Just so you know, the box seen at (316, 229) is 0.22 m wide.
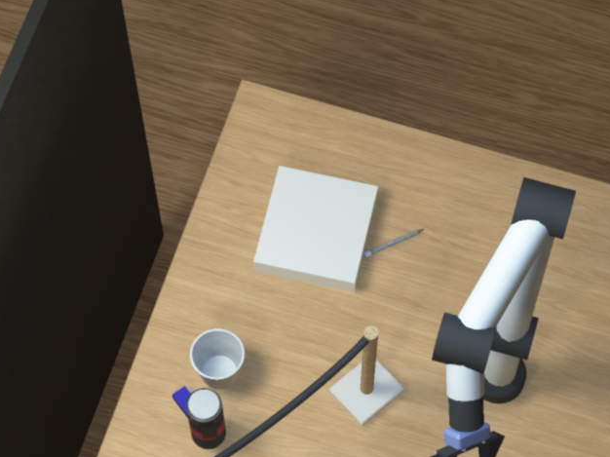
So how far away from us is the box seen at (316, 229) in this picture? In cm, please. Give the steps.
Actual span = 22.0 cm (as stated)
Endpoints: (265, 218), (366, 239)
Span in the image = √((366 − 265)² + (239 − 218)²) = 103 px
Focal length ≈ 1820 px
Distance = focal length × actual span / span in the image = 1820 × 22.0 / 103 = 388.7 cm
